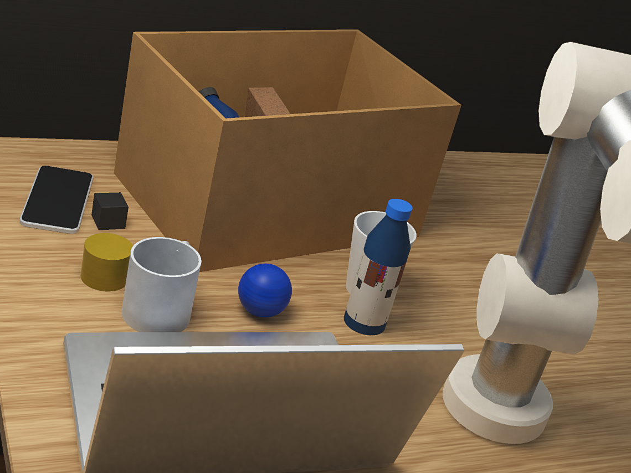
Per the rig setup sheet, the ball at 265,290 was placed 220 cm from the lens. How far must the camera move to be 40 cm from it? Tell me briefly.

That comes to 180 cm.

